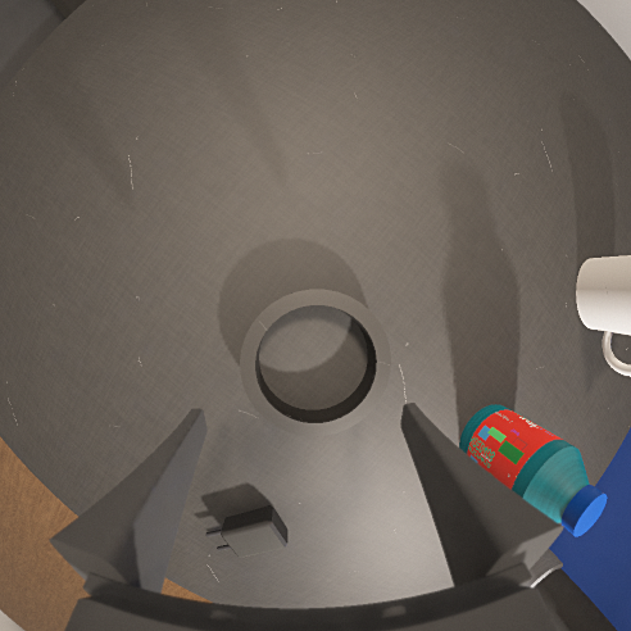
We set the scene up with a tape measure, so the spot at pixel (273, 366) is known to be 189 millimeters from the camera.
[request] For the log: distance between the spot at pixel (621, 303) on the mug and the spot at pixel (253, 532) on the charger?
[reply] 319 millimeters
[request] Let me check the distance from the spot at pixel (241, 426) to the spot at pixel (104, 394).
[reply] 105 millimeters
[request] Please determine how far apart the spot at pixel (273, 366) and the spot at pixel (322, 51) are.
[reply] 234 millimeters
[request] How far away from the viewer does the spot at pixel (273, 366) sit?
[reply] 189 millimeters
